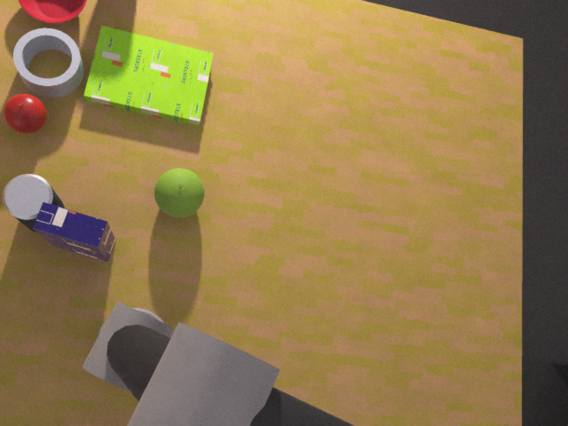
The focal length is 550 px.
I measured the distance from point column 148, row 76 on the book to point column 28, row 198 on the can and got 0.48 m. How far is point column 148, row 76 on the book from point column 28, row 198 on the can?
0.48 m

